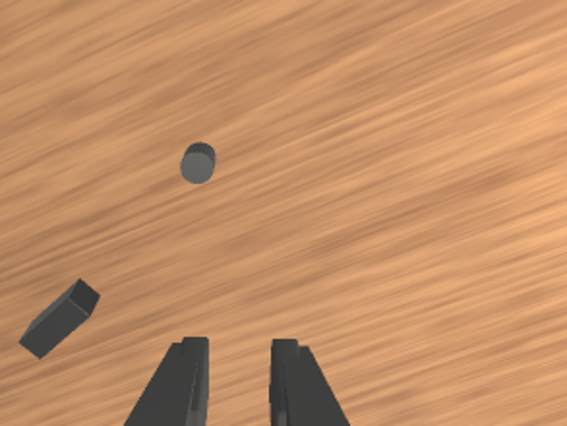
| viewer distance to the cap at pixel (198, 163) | 322mm |
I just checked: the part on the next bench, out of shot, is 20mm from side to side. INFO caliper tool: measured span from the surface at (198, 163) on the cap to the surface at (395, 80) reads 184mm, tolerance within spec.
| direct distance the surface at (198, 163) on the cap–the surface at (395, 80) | 184mm |
